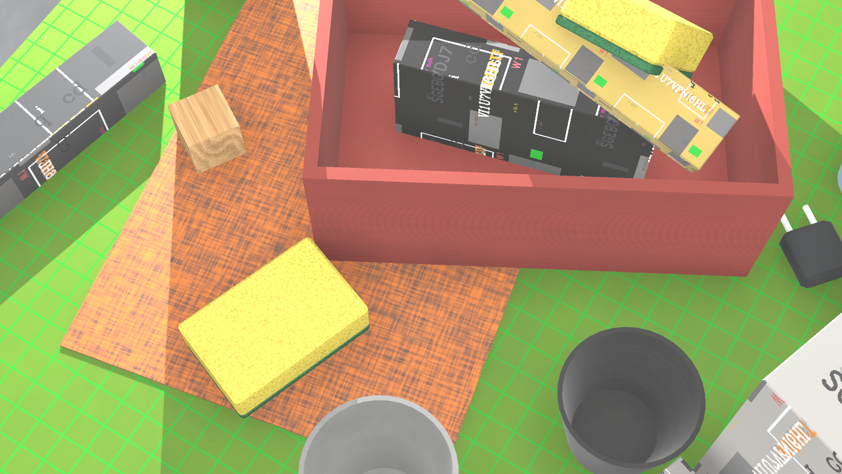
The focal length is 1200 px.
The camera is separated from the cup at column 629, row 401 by 796 millimetres.
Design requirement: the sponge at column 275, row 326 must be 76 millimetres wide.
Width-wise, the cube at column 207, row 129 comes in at 40 millimetres.
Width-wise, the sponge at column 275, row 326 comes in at 75 millimetres.
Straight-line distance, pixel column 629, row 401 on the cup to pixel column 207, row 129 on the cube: 346 millimetres.
